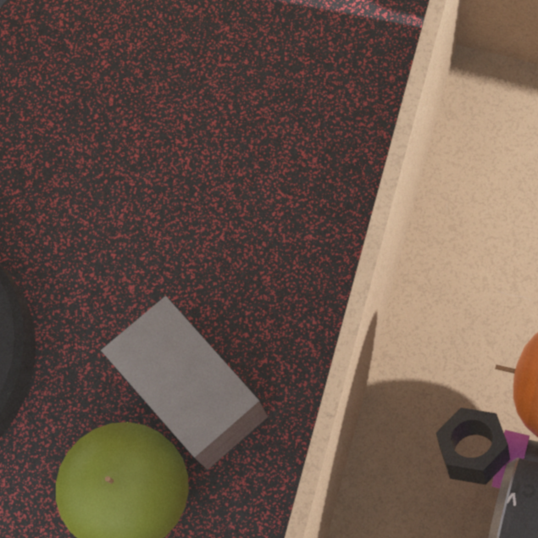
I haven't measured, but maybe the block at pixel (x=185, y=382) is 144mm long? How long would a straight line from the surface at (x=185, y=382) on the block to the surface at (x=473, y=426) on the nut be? 149mm
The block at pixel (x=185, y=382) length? 85mm
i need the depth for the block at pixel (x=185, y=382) 727mm
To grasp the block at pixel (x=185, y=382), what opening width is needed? 43mm
